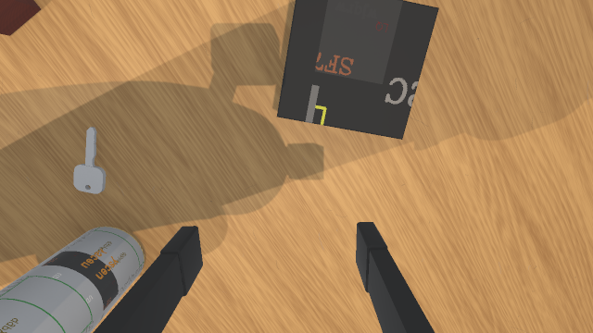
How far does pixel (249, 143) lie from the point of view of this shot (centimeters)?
20.6 centimetres
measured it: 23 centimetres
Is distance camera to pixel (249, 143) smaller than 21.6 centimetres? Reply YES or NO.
NO
